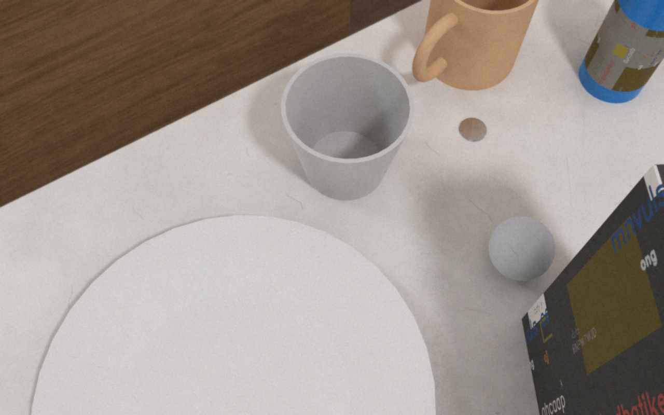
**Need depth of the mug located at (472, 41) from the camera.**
Roughly 48 cm.

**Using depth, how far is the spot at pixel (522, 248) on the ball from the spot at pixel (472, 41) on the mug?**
Roughly 15.7 cm.

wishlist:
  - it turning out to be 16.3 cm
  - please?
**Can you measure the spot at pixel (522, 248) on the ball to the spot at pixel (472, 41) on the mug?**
Roughly 15.7 cm.

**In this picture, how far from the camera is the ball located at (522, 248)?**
Roughly 42.3 cm.

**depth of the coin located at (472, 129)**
Roughly 51 cm.

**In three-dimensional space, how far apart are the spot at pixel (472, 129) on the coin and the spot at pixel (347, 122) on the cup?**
Roughly 9.7 cm.

